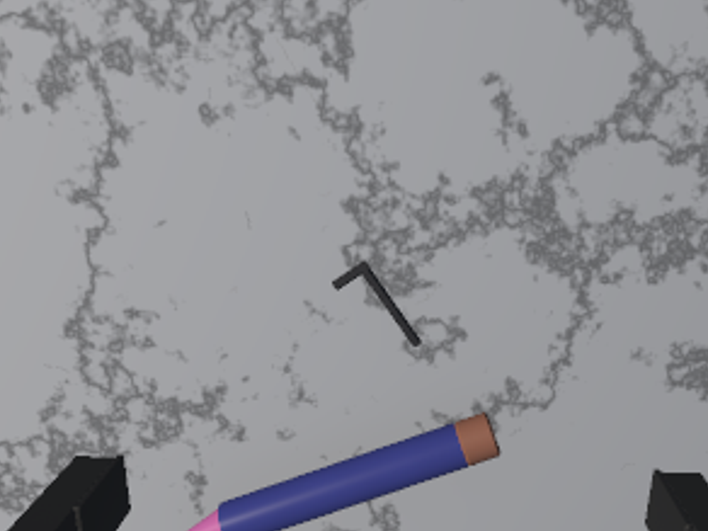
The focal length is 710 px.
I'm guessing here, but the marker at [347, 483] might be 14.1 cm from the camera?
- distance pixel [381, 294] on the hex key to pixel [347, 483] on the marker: 6.9 cm.
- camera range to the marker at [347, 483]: 24.8 cm.
